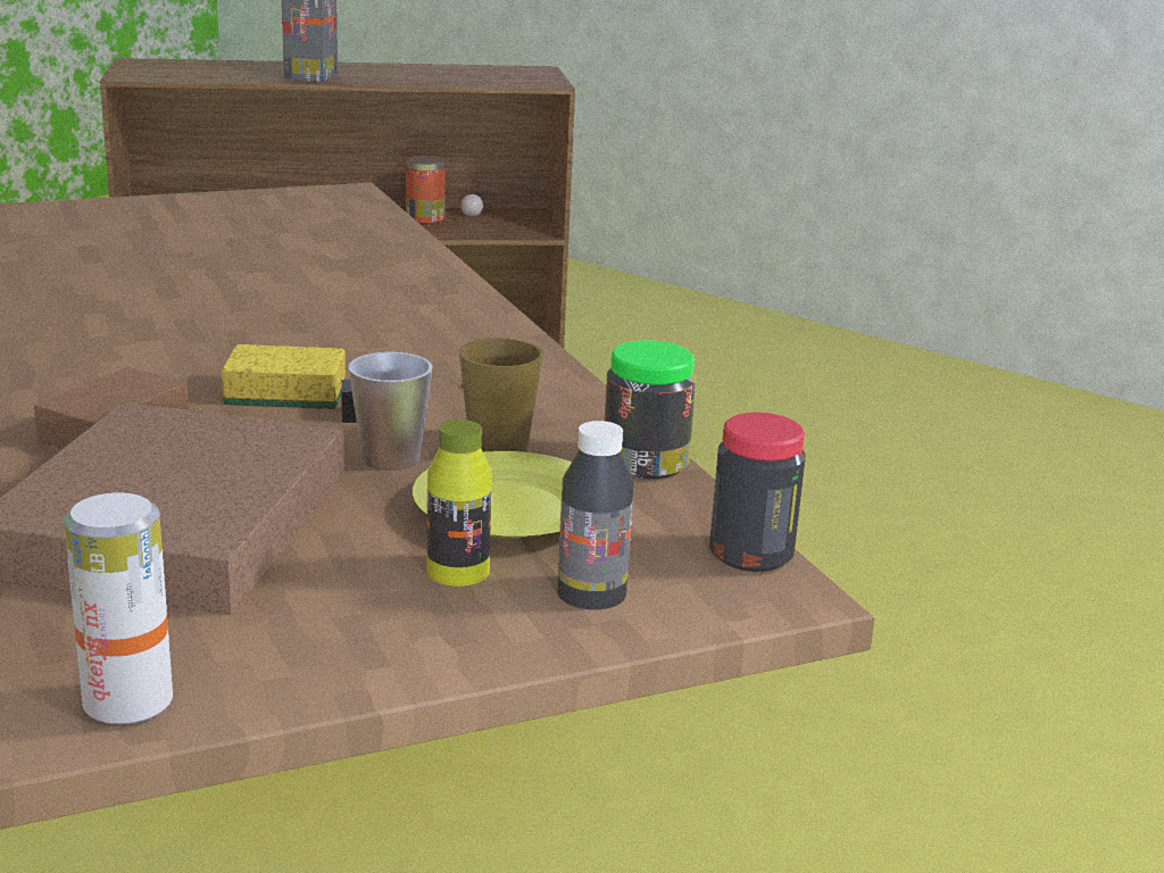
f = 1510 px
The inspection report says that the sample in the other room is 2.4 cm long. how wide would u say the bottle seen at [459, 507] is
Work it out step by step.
Distance from the camera ≈ 106.2 cm
Edge pixels: (427, 502), (489, 503)
Apparent size = sqrt((489 - 427)^2 + (503 - 502)^2) = 62 px
Physical size = distance from the camera * apparent size / focal length = 106.2 * 62 / 1510 = 4.4 cm
